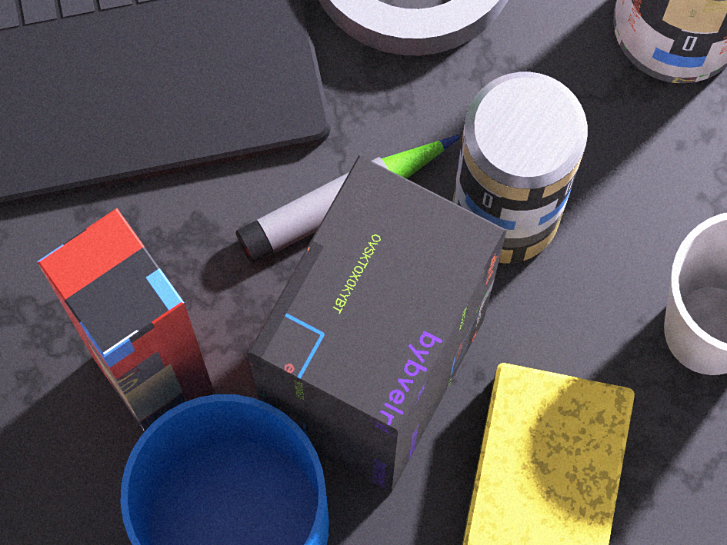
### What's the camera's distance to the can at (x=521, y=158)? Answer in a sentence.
I'd say 35.3in.

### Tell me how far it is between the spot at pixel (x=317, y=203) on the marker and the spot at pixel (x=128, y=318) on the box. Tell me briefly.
About 7.9in, straight-line.

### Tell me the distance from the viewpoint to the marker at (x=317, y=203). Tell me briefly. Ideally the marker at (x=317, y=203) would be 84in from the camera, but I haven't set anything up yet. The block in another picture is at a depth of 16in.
Depth: 39.9in.

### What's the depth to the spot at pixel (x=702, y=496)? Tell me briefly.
Looks like 39.2in.

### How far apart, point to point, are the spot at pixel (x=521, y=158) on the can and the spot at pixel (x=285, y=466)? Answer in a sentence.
My estimate is 7.9in.

